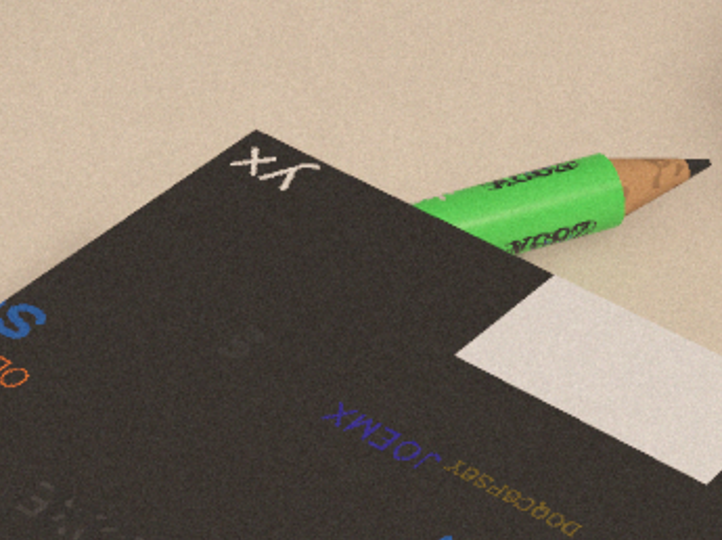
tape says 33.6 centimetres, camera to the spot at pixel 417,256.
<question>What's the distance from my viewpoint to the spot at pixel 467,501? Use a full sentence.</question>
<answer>The camera is separated from the spot at pixel 467,501 by 30.5 centimetres.</answer>
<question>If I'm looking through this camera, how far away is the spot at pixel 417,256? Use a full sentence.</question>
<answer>The camera is separated from the spot at pixel 417,256 by 33.6 centimetres.</answer>
